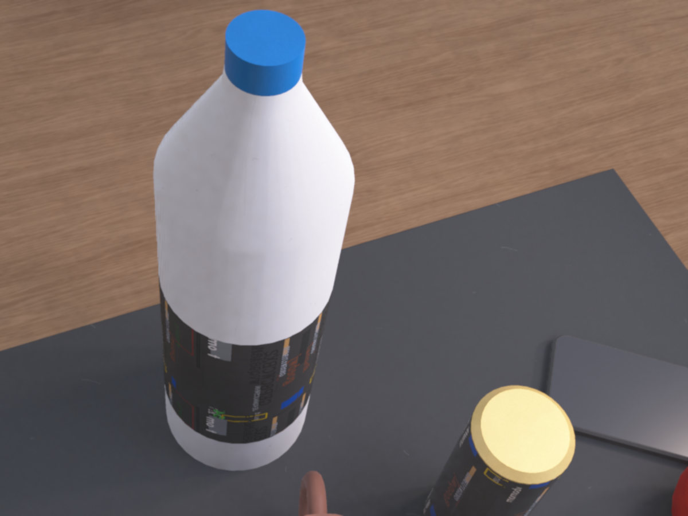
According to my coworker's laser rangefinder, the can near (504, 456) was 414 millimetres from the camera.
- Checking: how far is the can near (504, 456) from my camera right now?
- 414 millimetres
